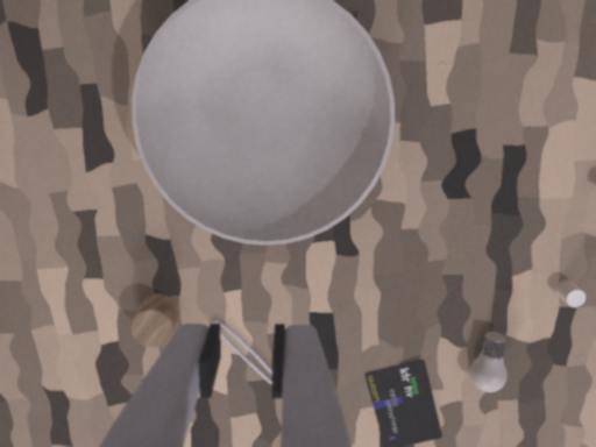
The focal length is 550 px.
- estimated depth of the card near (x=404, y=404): 50 cm
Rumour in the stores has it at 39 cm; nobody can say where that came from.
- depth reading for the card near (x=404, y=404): 50 cm
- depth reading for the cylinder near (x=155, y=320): 44 cm
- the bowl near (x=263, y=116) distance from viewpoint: 41 cm
